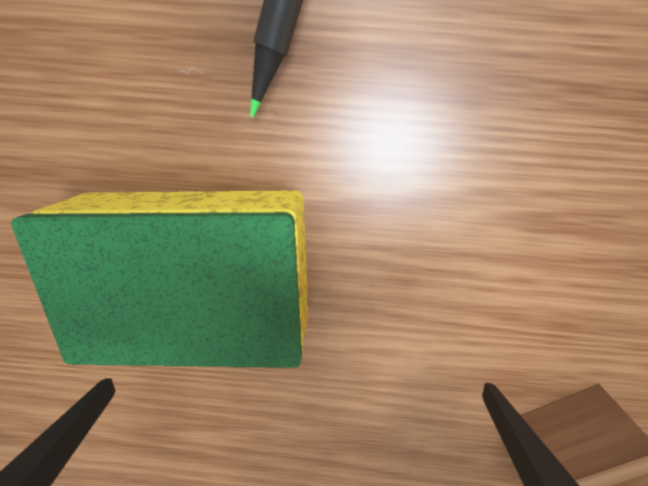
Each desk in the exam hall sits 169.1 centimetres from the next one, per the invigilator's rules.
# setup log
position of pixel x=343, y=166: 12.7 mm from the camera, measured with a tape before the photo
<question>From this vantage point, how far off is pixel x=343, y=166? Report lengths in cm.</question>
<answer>About 12.7 centimetres, going by the photo. Is 12.7 mm a typo?</answer>
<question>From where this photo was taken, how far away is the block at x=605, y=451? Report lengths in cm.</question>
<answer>13.8 centimetres</answer>
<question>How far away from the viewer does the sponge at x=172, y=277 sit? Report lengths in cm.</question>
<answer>10.9 centimetres</answer>
